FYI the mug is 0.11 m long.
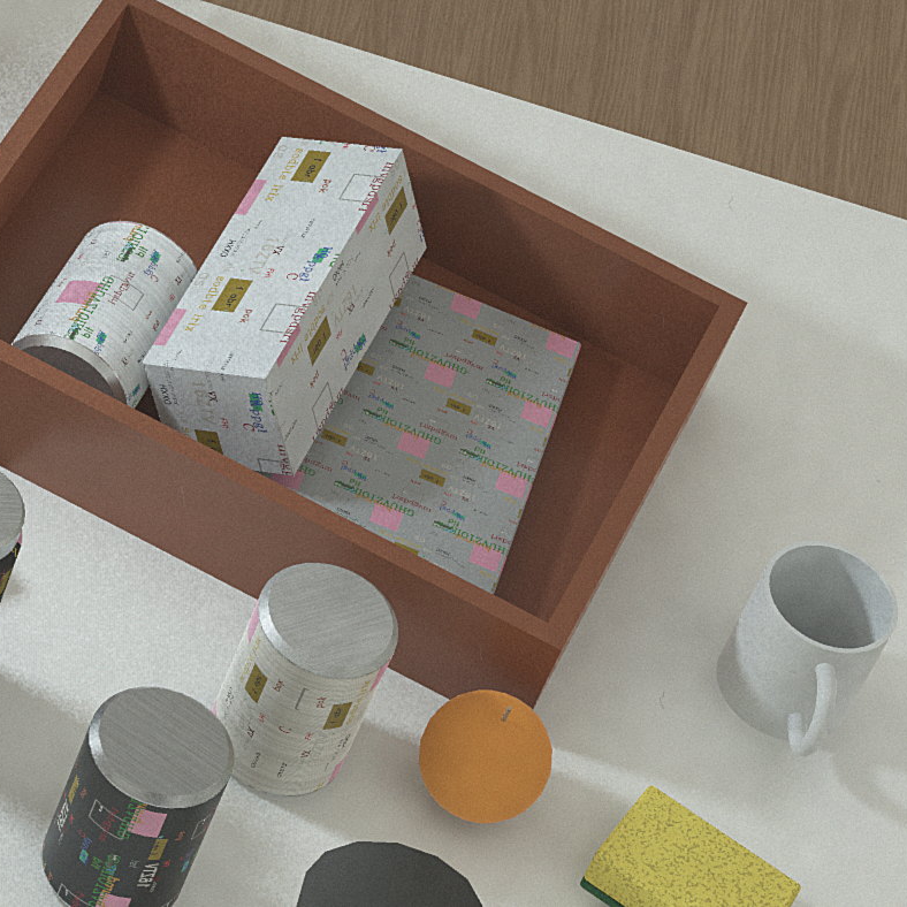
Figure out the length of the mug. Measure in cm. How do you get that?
True size ≈ 11.0 cm, as given
No estimate is needed, so the answer is 11.0 cm.
